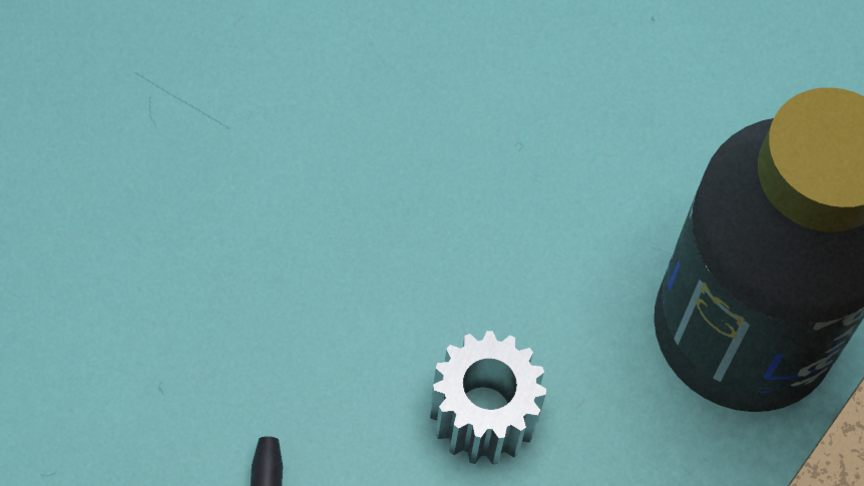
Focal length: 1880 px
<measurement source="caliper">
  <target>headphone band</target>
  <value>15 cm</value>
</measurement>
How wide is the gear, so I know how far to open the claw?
Approximately 2.8 cm.

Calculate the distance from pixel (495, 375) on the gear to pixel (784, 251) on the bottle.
Approximately 9.6 cm.

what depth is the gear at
Approximately 49.2 cm.

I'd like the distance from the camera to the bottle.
Approximately 42.9 cm.

